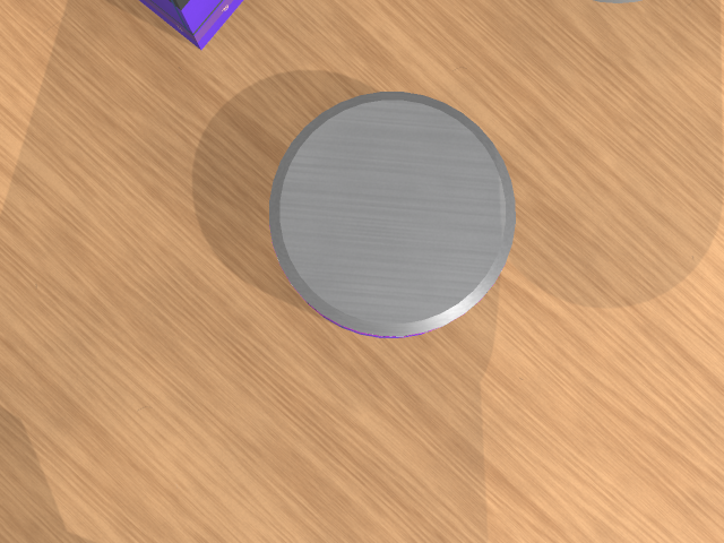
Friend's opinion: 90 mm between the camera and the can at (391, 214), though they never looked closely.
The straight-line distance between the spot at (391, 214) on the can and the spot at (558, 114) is 84 mm.
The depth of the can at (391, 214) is 366 mm.
